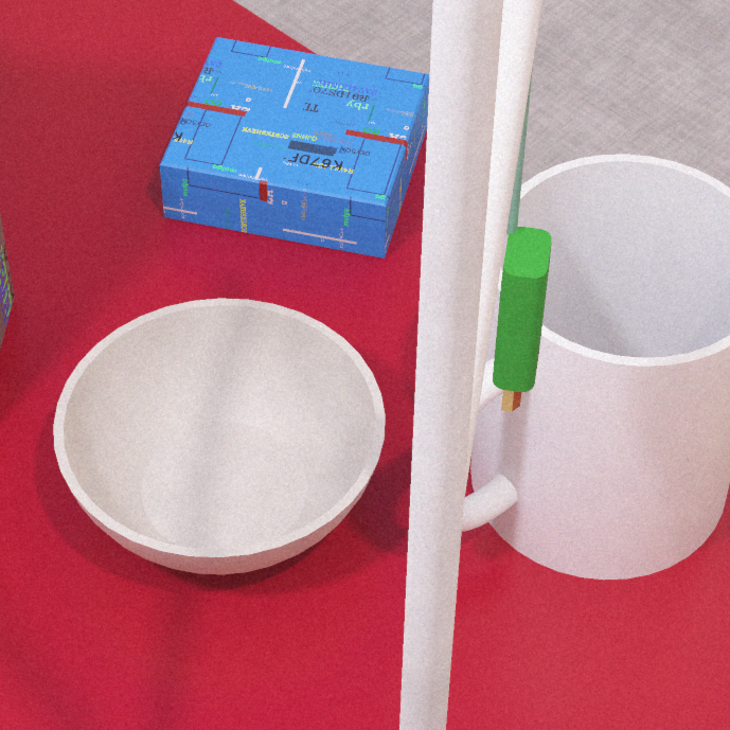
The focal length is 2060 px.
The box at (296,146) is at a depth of 0.72 metres.
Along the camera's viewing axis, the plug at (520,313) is 0.48 metres out.
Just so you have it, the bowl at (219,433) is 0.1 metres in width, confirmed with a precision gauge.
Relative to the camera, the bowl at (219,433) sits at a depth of 0.67 metres.
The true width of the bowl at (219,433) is 0.1 metres.
